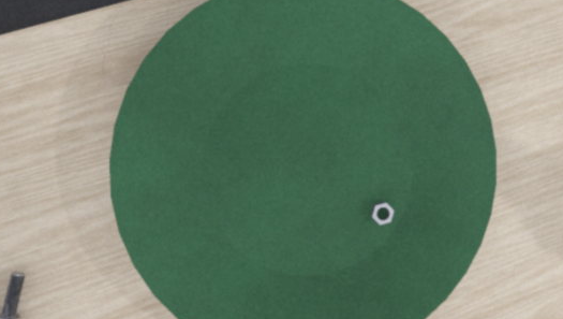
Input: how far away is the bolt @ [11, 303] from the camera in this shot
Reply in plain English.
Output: About 13.8 inches.
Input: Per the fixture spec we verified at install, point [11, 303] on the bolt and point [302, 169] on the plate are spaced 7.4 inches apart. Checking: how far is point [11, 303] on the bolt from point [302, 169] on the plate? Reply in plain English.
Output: No need to estimate: it's 7.4 inches.
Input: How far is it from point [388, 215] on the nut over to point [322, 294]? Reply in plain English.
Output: I get 2.6 inches.
